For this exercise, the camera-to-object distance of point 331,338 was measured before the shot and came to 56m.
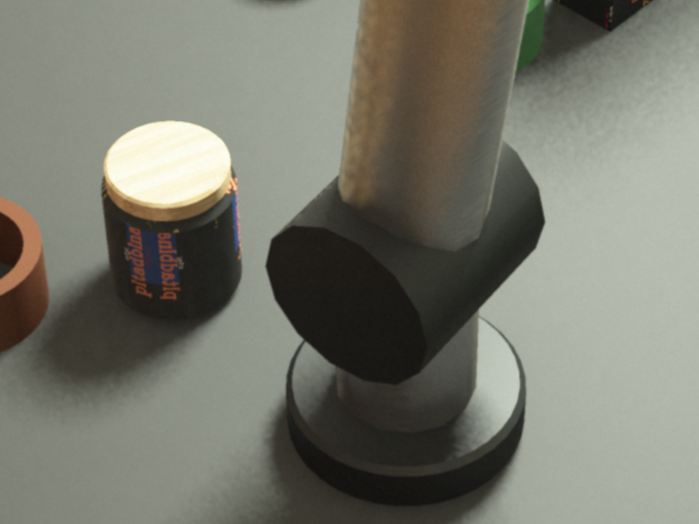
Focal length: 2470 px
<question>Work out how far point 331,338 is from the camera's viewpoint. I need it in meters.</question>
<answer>About 1.38m, going by the photo. Is 56m a typo?</answer>
